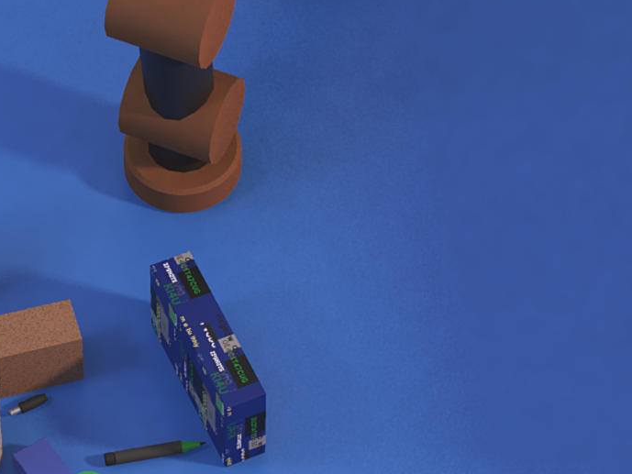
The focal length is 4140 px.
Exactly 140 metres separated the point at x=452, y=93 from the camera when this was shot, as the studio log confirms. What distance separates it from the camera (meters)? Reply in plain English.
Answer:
140 metres can't be right. It looks like about 3.8 metres.
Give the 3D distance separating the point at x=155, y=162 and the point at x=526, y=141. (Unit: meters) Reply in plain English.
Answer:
~0.34 metres
